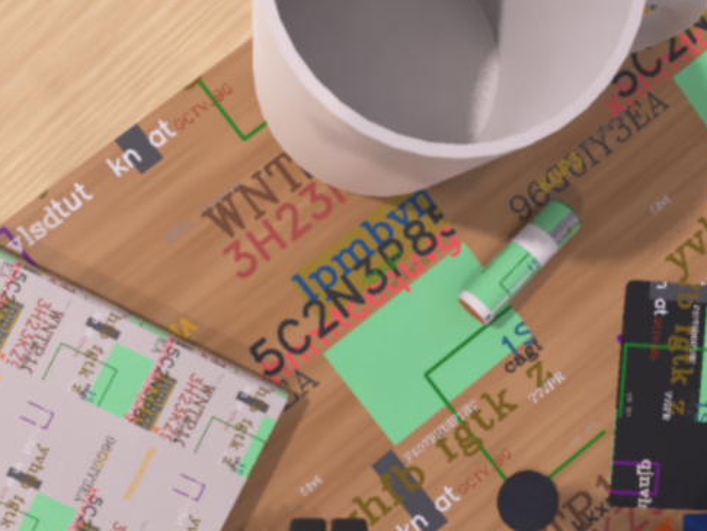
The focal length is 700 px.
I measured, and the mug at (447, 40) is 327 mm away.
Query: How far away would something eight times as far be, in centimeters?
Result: 261.6 cm
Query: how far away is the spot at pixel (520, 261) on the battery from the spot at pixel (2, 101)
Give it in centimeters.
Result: 24.1 cm
